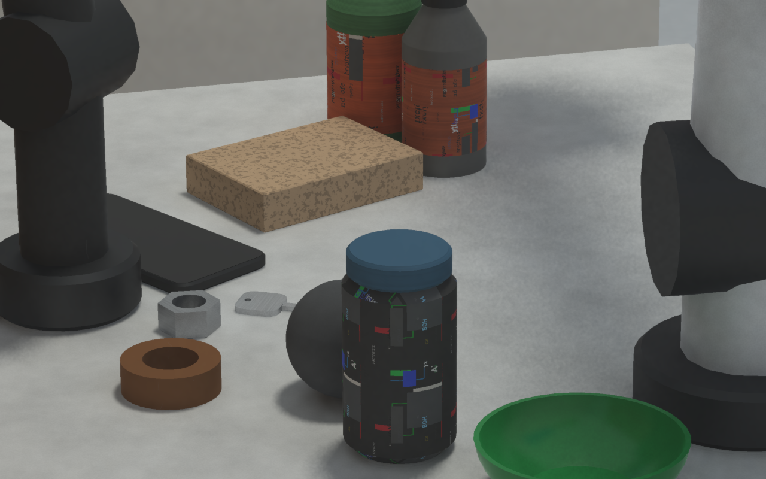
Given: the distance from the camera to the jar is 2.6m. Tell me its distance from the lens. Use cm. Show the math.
Depth ~ 260.0 cm (your figure)
So the depth is 260.0 cm.
